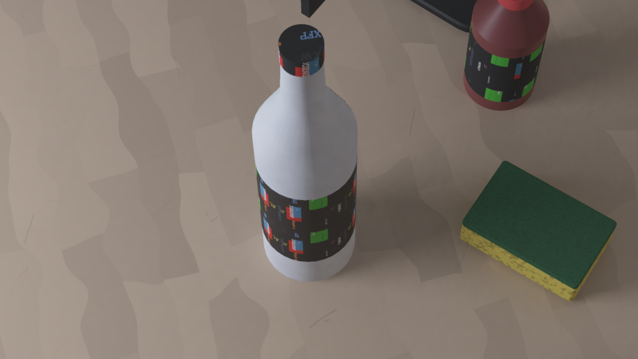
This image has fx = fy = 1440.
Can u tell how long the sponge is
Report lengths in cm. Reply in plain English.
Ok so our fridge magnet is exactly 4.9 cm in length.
I make the sponge about 10.8 cm.
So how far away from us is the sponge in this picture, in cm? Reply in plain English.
Estimated at 116.2 cm.
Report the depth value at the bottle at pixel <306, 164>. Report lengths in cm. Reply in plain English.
Close to 100.6 cm.
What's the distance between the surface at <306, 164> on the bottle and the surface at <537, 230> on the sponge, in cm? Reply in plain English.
Estimated: 24.8 cm.
